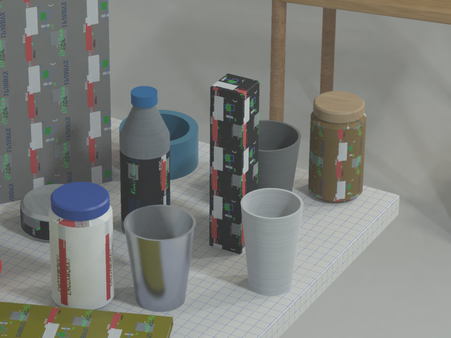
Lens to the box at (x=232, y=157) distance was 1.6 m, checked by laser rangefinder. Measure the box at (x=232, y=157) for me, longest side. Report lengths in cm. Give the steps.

Depth ~ 160.0 cm, as given
Edge pixels: (233, 252), (234, 75)
Size in the image = sqrt((234 - 233)**2 + (252 - 75)**2) = 177 px
Focal length ~ 1920 px
Real size = depth * size in the image / focal length = 160.0 * 177 / 1920 = 14.8 cm
